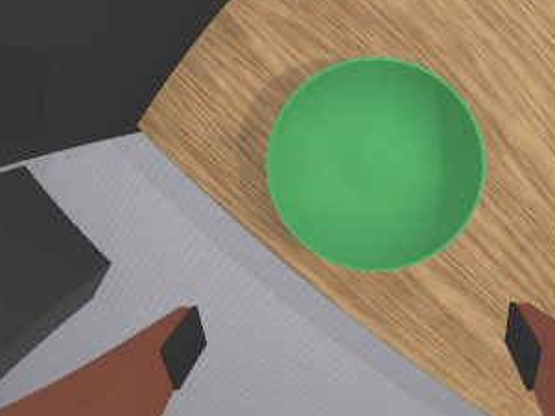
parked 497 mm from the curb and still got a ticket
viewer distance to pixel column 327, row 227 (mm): 362
